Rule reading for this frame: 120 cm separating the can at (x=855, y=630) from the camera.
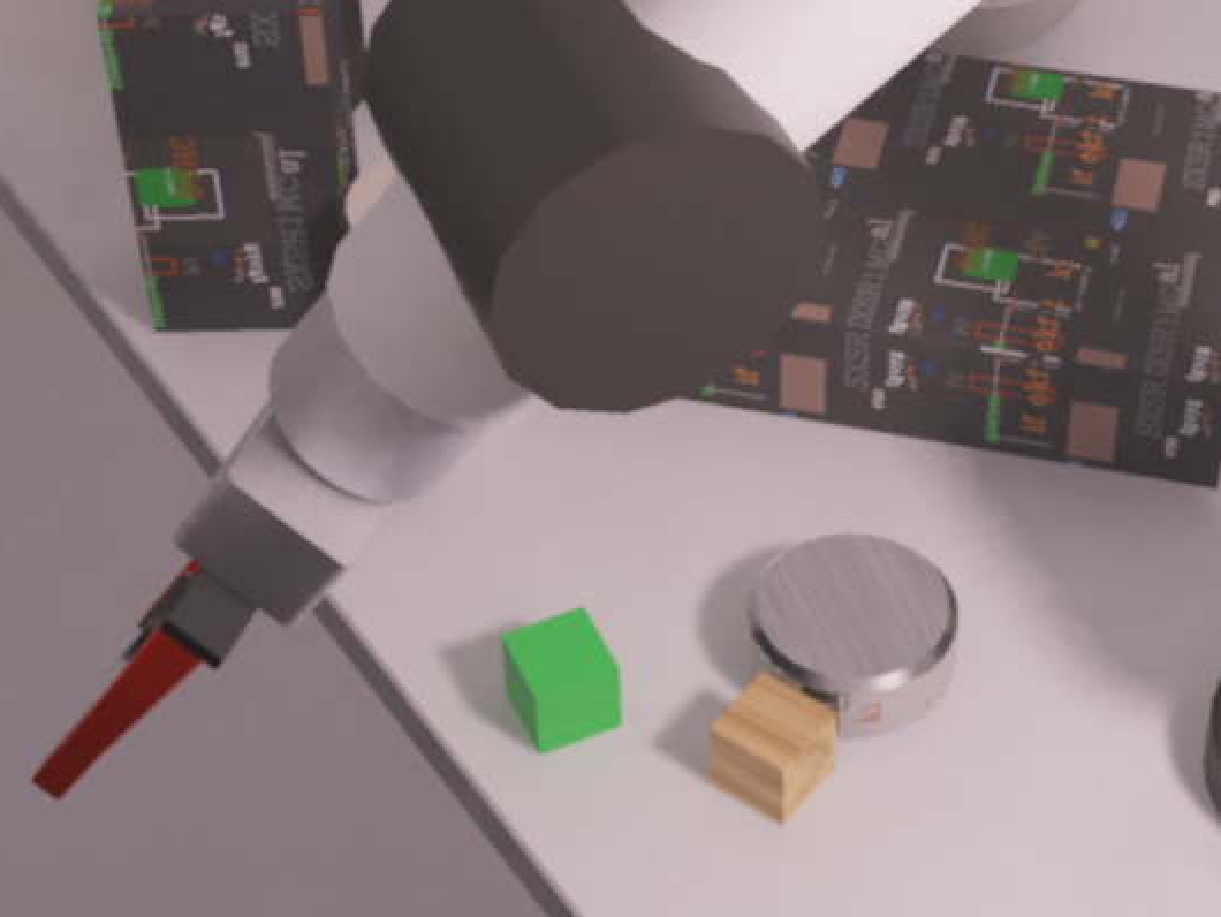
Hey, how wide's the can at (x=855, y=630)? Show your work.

Depth ≈ 120.0 cm (given)
Edge pixels: (747, 634), (957, 634)
Size in pixels = 957 − 747 = 210 px
Focal length ≈ 3020 px
Real size = depth × size in pixels / focal length = 120.0 × 210 / 3020 = 8.3 cm
